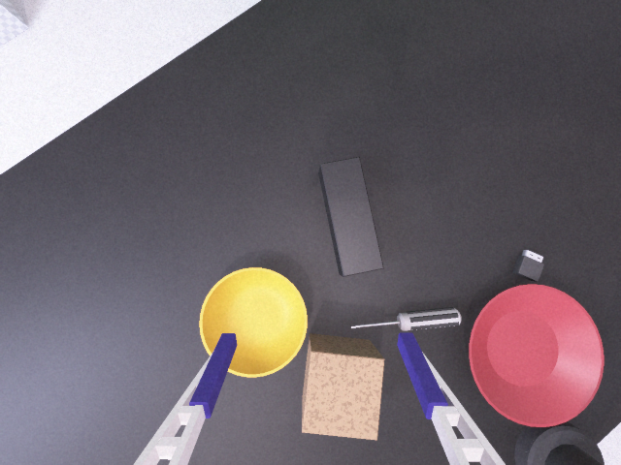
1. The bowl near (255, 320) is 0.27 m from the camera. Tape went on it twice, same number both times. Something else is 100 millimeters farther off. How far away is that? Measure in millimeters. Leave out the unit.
370
